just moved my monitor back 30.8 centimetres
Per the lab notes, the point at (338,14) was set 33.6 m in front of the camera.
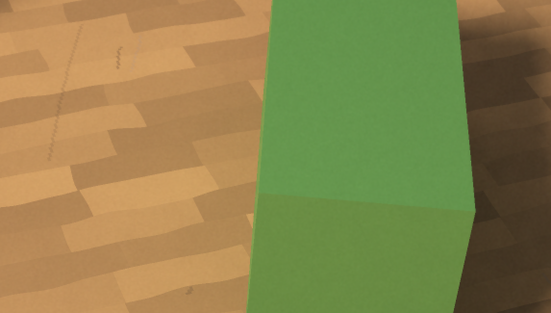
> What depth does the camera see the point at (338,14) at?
It looks closer to 33.6 centimetres, so I'd double-check that 33.6 m.
